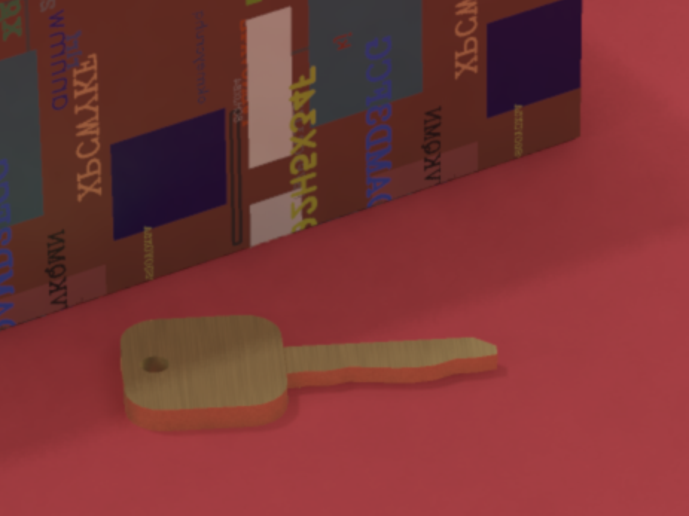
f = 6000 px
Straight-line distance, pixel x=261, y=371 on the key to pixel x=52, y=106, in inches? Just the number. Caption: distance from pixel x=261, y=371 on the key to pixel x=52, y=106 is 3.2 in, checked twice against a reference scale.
3.2

